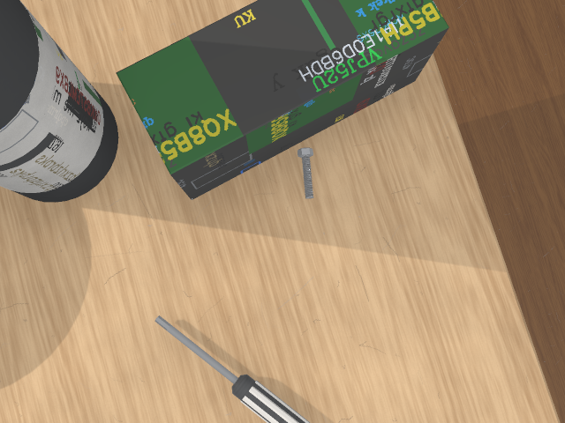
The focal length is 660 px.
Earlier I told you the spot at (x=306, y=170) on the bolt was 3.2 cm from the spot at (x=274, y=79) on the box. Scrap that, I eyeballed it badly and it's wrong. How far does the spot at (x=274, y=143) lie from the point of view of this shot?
41.8 cm
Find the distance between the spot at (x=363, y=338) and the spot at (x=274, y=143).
14.4 cm
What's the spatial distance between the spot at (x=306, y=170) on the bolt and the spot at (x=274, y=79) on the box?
9.6 cm
